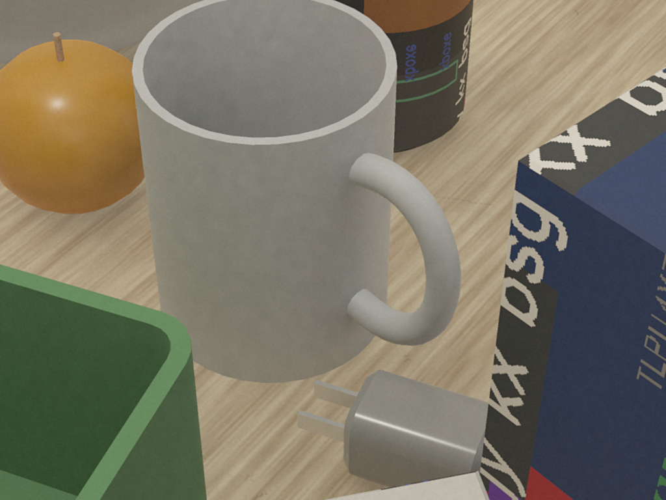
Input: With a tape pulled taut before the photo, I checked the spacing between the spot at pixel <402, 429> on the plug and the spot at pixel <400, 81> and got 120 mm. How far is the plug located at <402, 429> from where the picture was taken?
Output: 305 mm
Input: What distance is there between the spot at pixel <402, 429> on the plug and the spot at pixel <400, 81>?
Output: 120 mm
